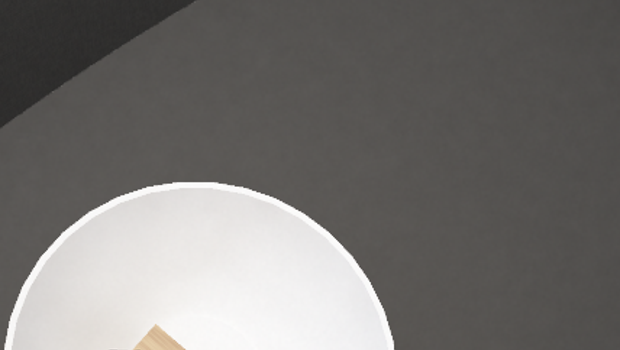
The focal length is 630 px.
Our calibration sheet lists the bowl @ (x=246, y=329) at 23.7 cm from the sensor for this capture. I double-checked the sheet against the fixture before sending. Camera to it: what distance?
23.7 cm
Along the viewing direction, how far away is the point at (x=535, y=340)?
approximately 26.9 cm
